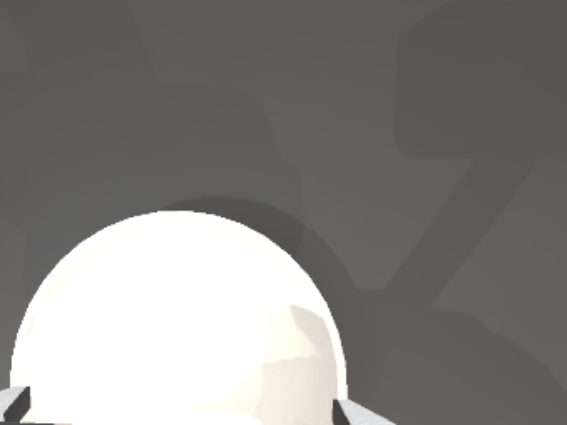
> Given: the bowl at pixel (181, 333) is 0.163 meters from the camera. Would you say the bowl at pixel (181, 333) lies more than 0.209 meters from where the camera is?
No
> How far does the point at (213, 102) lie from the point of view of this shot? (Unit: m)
0.187 meters
